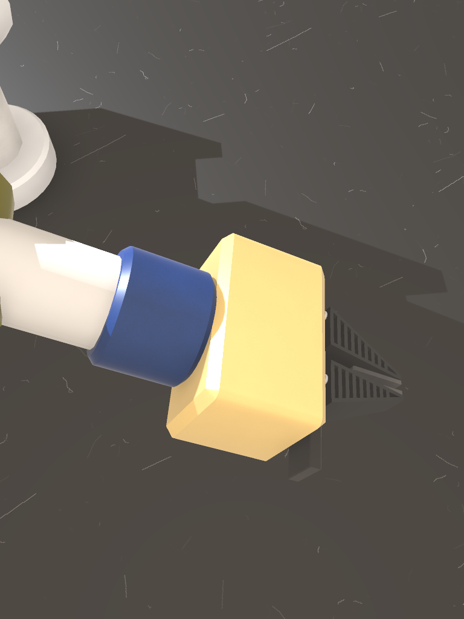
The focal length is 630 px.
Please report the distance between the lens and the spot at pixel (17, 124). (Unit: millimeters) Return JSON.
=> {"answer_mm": 623}
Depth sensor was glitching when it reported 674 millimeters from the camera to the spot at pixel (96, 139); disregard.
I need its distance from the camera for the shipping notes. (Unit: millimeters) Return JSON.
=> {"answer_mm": 659}
